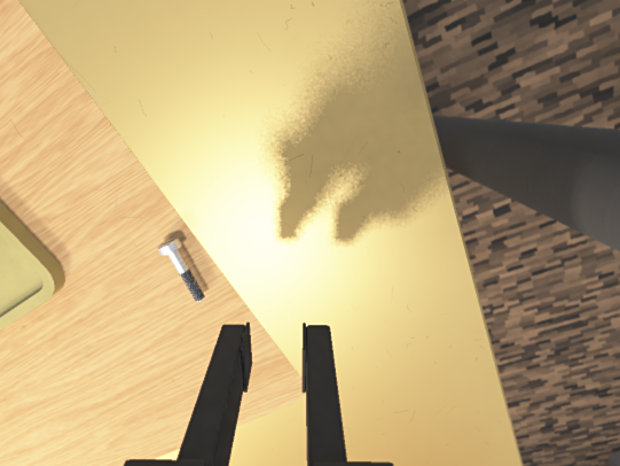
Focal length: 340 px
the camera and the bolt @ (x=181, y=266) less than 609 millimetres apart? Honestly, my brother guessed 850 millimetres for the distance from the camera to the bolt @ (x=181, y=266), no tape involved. Yes
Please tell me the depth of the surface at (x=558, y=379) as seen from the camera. The distance from the camera to the surface at (x=558, y=379) is 1374 millimetres.
